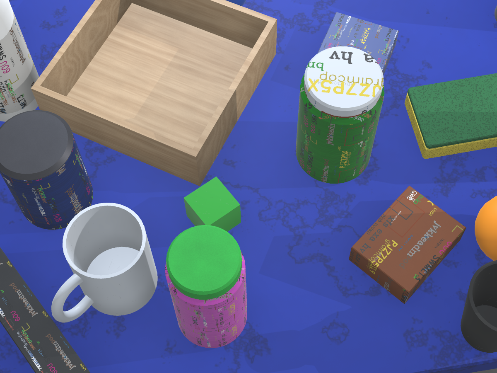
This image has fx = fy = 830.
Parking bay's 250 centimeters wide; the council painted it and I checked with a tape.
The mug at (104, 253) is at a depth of 81.3 centimeters.
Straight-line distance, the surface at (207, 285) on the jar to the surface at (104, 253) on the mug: 19.3 centimeters.
